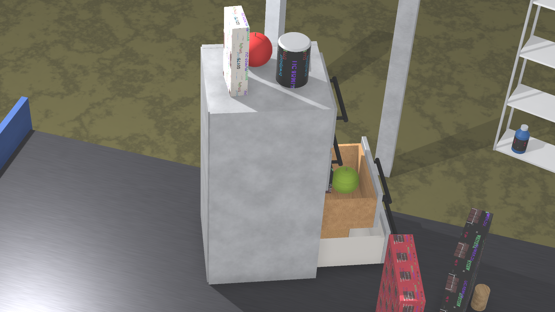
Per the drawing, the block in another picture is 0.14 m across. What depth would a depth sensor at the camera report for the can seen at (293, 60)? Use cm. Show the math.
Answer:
True size ≈ 7.2 cm
Edge pixels: (277, 59), (309, 61)
Size in the image = sqrt((309 - 277)^2 + (61 - 59)^2) = 32 px
Focal length ≈ 1010 px
Depth = focal length * true size / size in the image = 1010 * 7.2 / 32 = 227.2 cm
